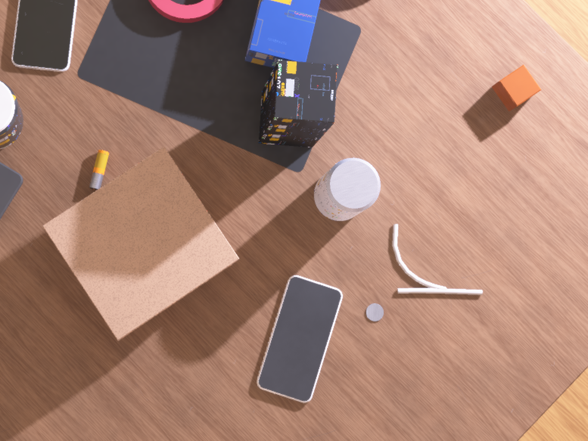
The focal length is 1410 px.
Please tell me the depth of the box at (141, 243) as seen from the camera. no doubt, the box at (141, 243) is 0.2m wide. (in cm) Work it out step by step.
True size ≈ 20.0 cm (your figure)
Edge pixels: (80, 283), (201, 202)
Size in the image = sqrt((201 - 80)^2 + (283 - 202)^2) = 146 px
Distance = focal length * true size / size in the image = 1410 * 20.0 / 146 = 193.2 cm
